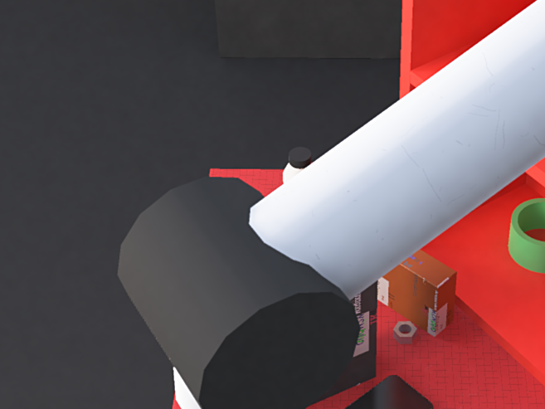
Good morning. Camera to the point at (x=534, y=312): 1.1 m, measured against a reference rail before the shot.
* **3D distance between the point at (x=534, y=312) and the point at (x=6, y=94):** 1.5 m
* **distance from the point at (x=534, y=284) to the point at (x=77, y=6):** 1.6 m
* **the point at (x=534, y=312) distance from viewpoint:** 1.1 m
